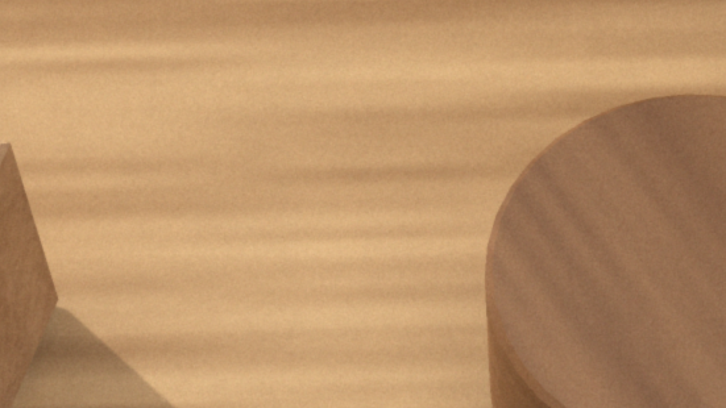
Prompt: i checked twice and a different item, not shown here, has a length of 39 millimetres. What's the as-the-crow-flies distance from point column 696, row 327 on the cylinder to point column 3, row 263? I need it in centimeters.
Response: Roughly 7.1 cm

